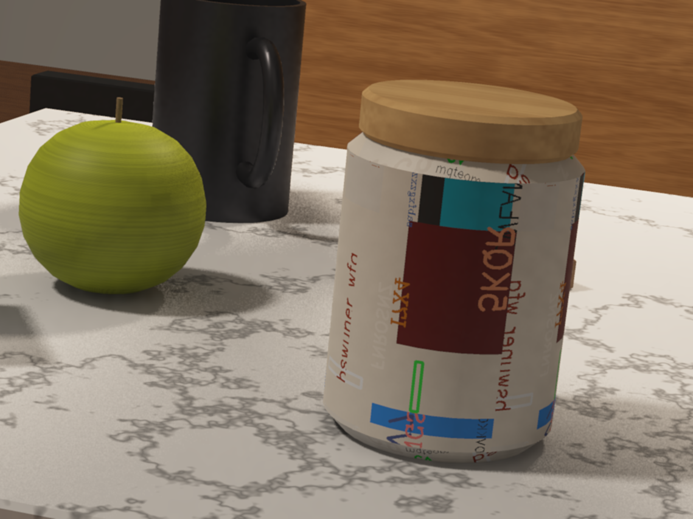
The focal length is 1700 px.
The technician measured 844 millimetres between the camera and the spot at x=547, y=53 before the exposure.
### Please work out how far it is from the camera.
844 millimetres.

